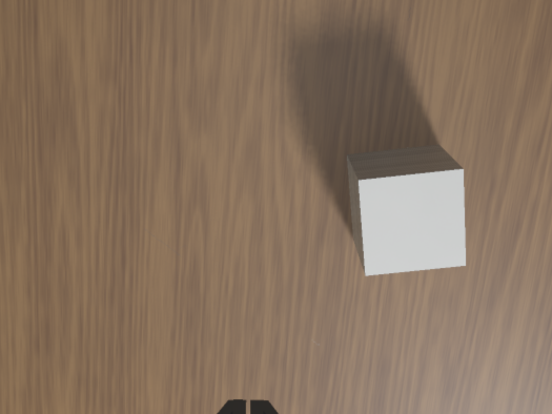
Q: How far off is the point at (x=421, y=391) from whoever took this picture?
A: 0.38 m.
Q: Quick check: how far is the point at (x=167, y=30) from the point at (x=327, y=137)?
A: 0.08 m.
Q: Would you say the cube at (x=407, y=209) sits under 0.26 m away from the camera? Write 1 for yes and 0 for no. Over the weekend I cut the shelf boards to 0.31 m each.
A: 0
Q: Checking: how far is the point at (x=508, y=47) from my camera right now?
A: 0.33 m.
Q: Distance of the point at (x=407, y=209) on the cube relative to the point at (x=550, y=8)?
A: 0.11 m.
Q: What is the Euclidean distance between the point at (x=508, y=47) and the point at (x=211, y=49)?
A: 0.13 m.
